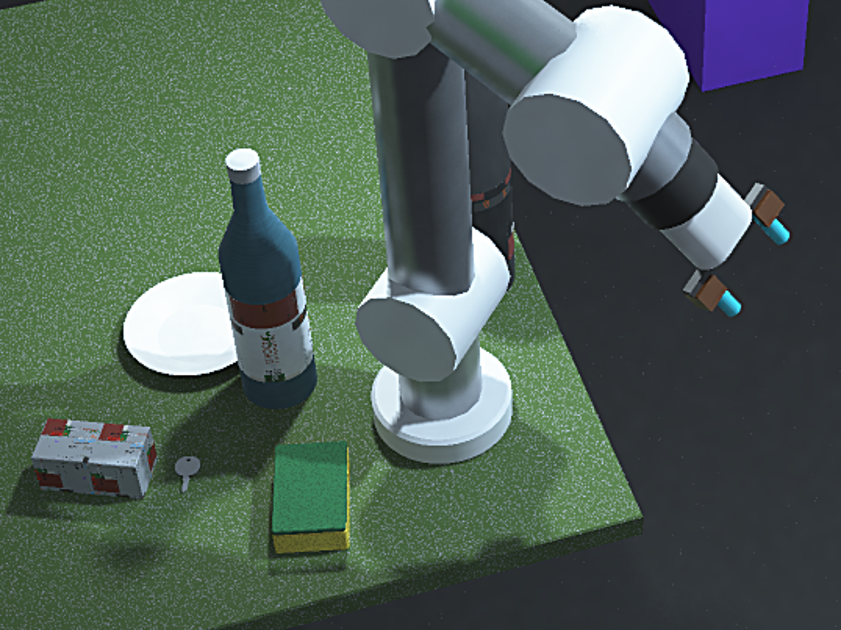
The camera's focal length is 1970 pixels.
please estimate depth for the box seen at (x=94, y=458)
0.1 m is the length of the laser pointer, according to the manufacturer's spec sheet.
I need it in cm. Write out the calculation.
True size ~ 11.5 cm
Edge pixels: (34, 452), (155, 463)
Apparent size = sqrt((155 - 34)**2 + (463 - 452)**2) = 121 px
Depth = focal length * true size / apparent size = 1970 * 11.5 / 121 = 187.2 cm
